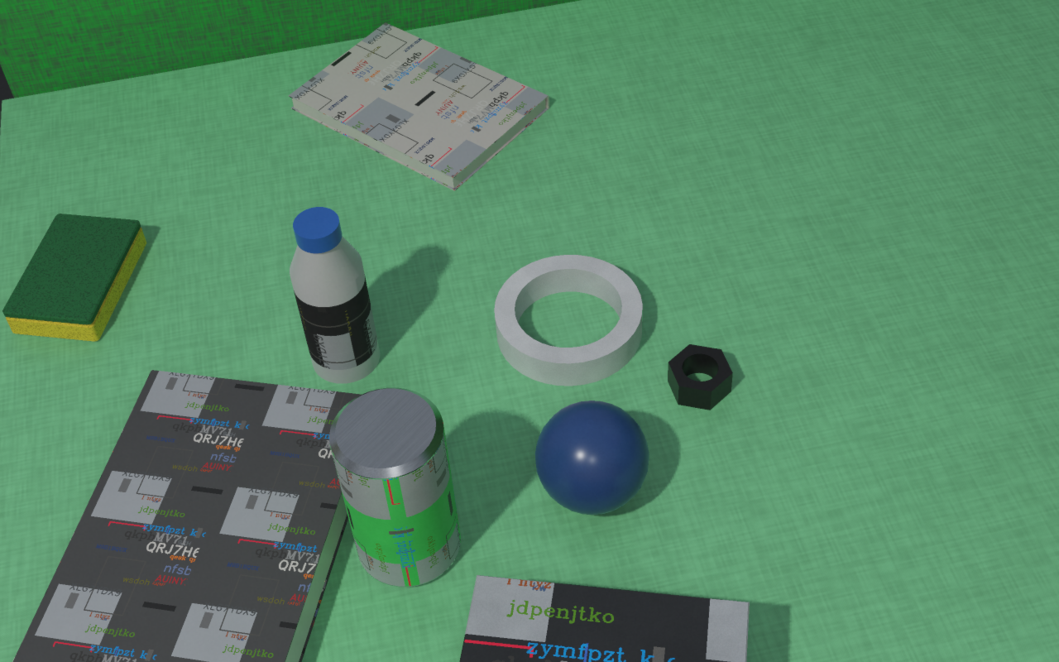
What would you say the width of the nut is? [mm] 44
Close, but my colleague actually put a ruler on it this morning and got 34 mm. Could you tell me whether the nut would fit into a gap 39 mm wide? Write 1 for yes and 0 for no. 1
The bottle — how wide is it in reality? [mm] 36
